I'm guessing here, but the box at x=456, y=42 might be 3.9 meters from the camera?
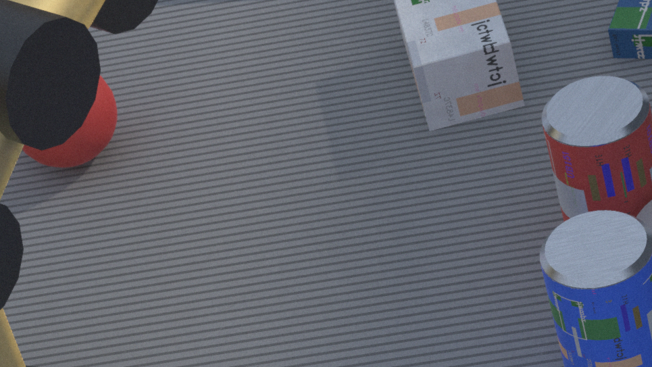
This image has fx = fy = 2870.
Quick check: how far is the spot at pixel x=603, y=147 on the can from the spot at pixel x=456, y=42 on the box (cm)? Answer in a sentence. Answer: They're about 23cm apart.
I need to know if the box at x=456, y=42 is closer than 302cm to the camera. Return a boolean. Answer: true
